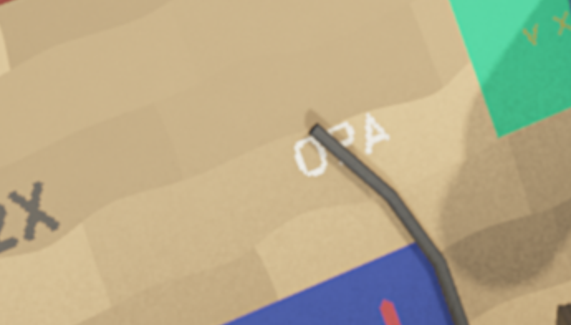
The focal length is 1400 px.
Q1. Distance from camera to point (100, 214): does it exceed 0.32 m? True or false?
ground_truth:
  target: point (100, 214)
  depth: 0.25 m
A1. False.

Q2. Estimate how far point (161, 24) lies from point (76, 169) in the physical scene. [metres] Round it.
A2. 0.03

